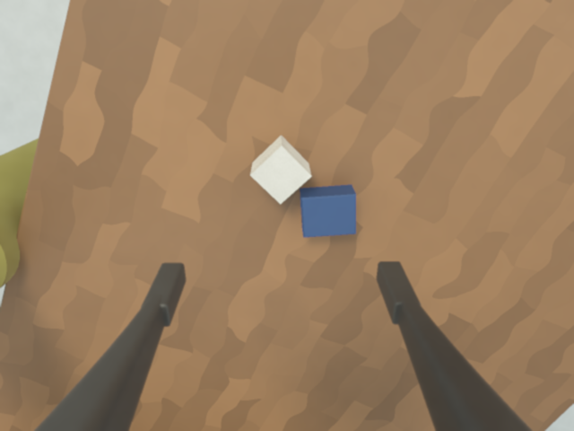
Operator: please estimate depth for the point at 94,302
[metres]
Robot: 0.343 m
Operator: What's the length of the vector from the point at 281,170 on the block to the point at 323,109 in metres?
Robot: 0.053 m
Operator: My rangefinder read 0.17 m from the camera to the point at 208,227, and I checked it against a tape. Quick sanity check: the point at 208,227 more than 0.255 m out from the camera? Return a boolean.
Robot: False
